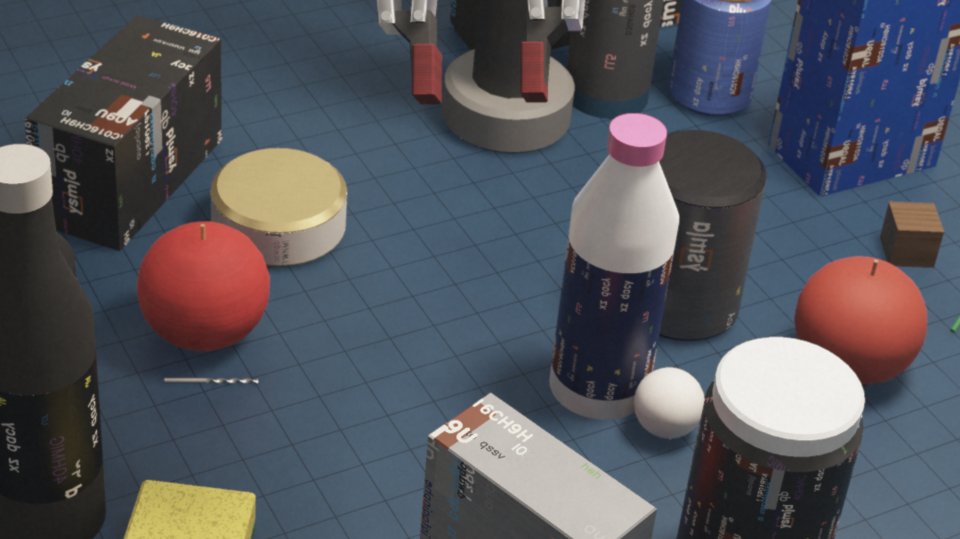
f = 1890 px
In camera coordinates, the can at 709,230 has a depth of 108.9 cm.
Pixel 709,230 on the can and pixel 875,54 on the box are 20.5 cm apart.
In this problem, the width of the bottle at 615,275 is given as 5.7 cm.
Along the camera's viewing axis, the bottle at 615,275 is 101.7 cm out.
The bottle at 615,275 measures 5.7 cm across.
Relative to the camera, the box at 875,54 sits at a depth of 120.6 cm.
